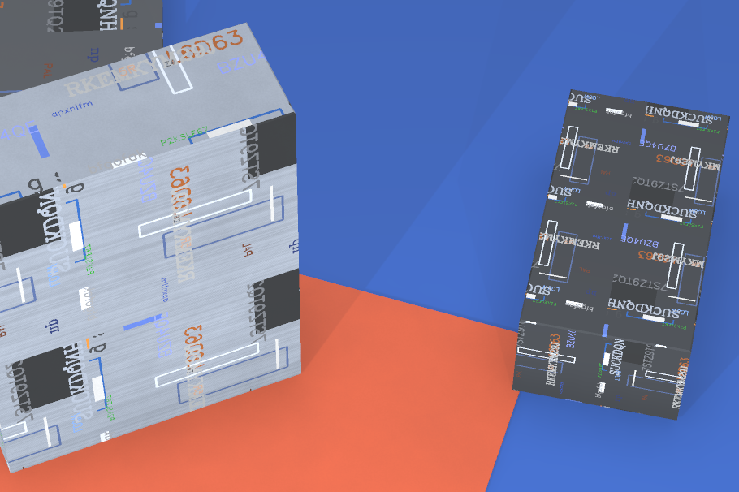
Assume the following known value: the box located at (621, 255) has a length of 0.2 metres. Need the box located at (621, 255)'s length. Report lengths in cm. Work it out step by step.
True span = 20.0 cm (as stated)
So the length is 20.0 cm.
